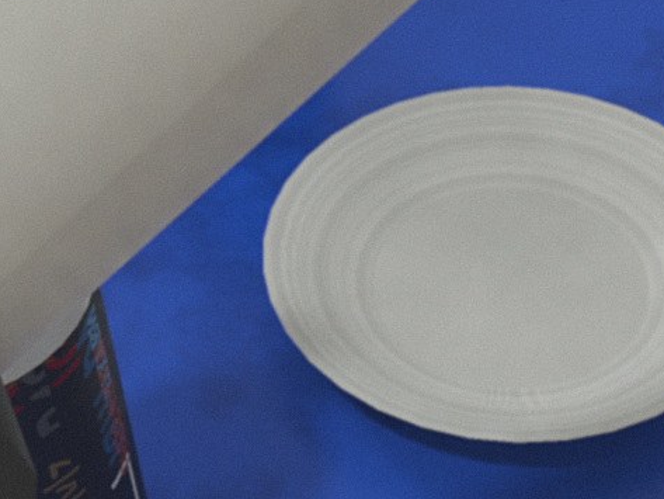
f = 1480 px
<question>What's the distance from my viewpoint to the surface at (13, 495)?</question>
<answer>Its depth is about 221 millimetres.</answer>
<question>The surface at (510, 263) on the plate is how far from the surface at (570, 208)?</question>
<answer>Straight line: 40 millimetres.</answer>
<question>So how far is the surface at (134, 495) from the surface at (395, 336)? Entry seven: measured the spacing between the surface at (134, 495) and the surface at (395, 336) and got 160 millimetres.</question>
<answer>It comes to 160 millimetres.</answer>
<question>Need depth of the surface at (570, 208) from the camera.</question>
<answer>603 millimetres from the camera.</answer>
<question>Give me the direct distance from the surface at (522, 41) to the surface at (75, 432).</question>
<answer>It comes to 376 millimetres.</answer>
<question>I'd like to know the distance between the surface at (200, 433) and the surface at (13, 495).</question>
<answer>I get 308 millimetres.</answer>
